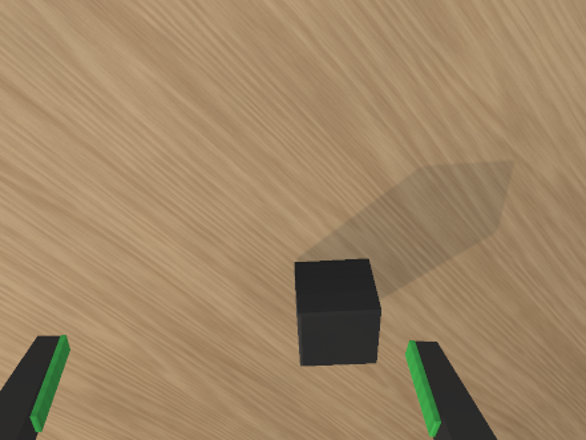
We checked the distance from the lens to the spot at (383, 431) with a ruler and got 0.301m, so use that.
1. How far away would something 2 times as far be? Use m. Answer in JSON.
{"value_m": 0.602}
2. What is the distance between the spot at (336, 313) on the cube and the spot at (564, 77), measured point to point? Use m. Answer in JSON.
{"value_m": 0.111}
